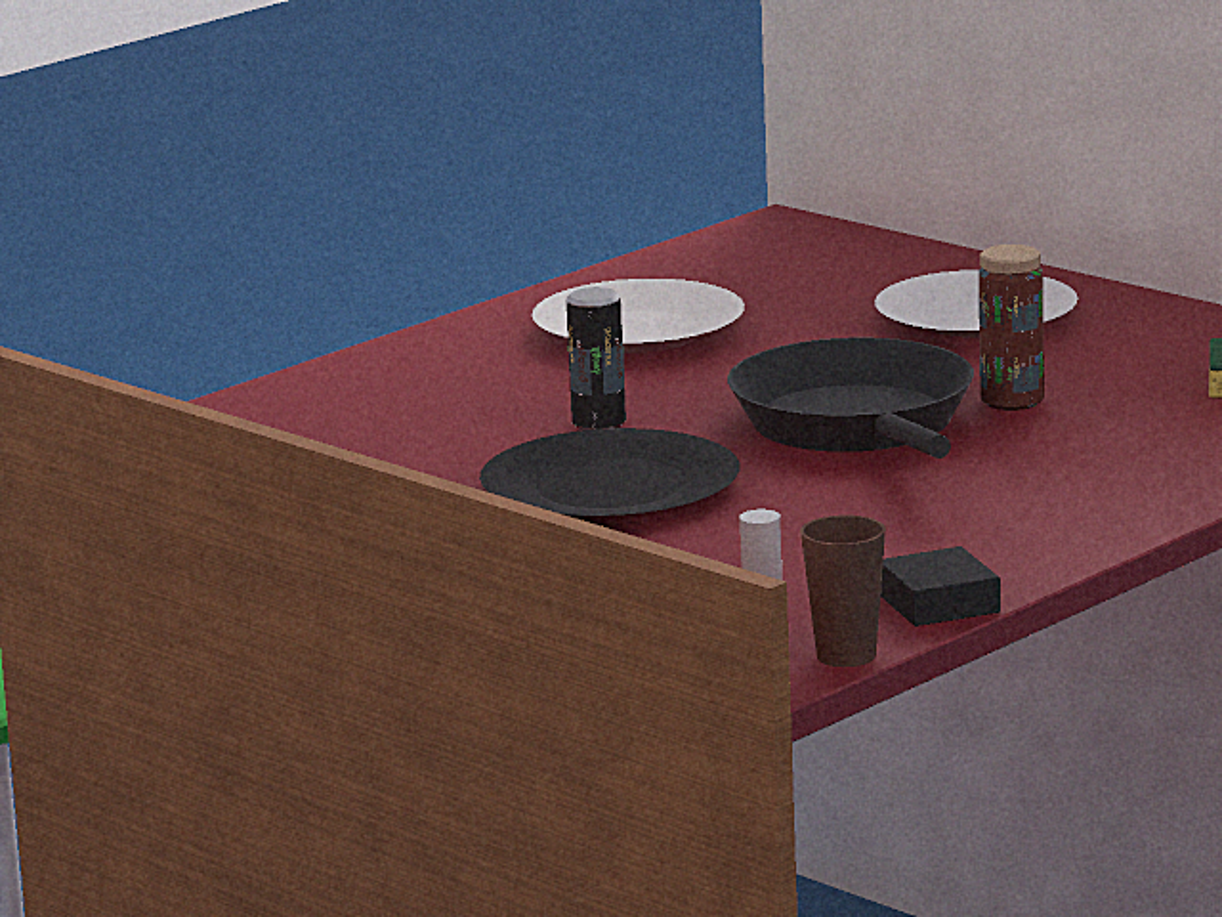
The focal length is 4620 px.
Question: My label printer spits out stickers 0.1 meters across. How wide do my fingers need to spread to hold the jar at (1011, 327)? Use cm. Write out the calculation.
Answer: Distance from the camera ≈ 448.4 cm
Opposite edges: (981, 328), (1044, 327)
Apparent span = √((1044 - 981)² + (328 - 327)²) = 63 px
Physical span = distance from the camera · apparent span / focal length = 448.4 · 63 / 4620 = 6.1 cm
